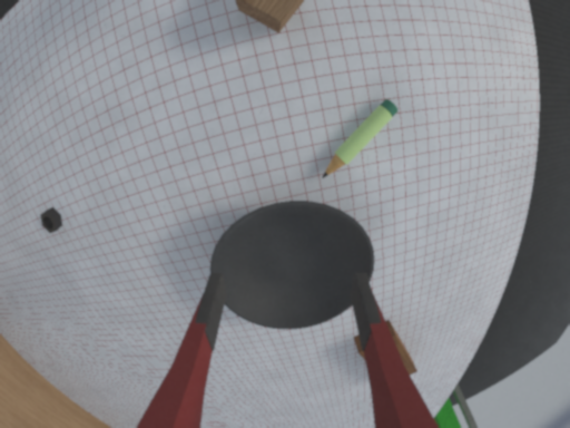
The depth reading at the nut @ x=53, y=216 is 0.22 m.
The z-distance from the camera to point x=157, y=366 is 0.37 m.
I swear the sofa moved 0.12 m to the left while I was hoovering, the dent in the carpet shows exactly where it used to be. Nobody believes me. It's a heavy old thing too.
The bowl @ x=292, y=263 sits 0.27 m from the camera.
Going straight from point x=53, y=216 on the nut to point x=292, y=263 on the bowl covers 0.28 m.
